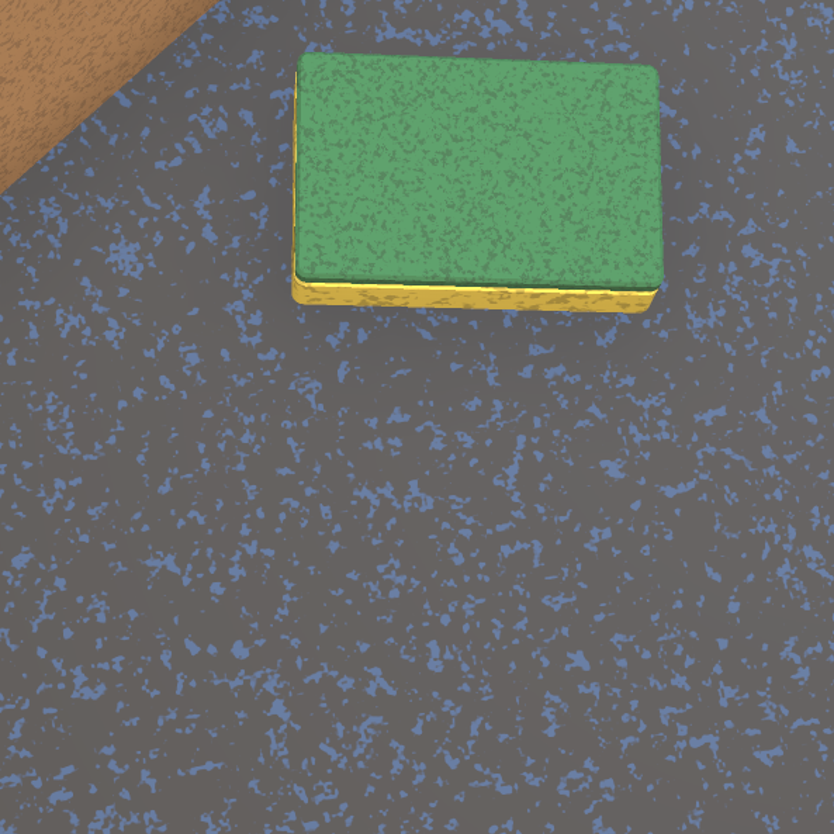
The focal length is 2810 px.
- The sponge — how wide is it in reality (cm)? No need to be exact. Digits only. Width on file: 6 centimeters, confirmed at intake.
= 6
